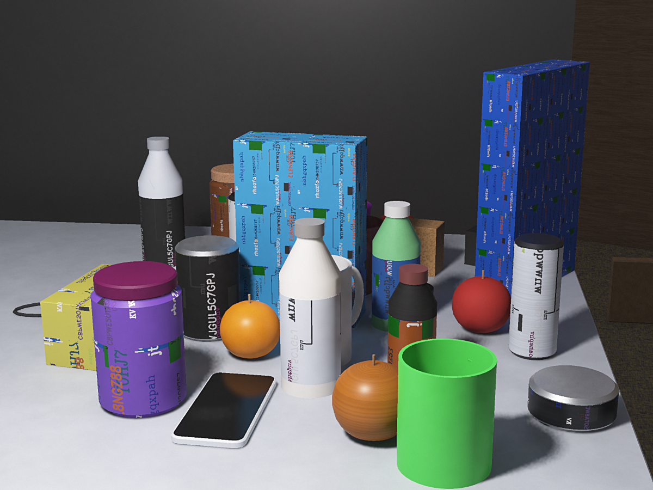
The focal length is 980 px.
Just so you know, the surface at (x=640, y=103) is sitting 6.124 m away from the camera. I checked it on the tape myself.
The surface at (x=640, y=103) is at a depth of 6.124 m.
